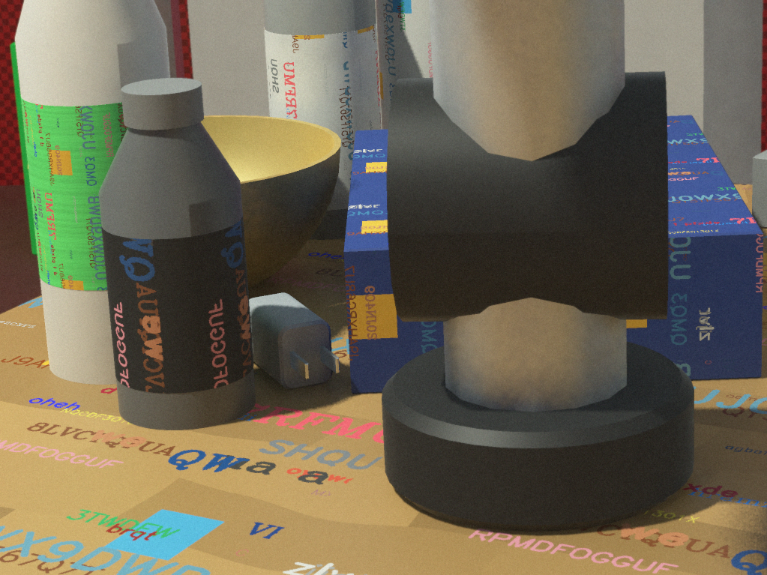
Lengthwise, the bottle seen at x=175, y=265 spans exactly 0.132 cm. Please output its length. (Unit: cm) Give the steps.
0.132 cm can't be right, so I'll go by the picture.
Distance: about 76.9 cm
Opposite edges: (160, 79), (188, 429)
Size in pixels = sqrt((188 - 160)^2 + (429 - 79)^2) = 351 px
Focal length: about 2040 px
Actual size = distance * size in pixels / focal length = 76.9 * 351 / 2040 = 13.2 cm
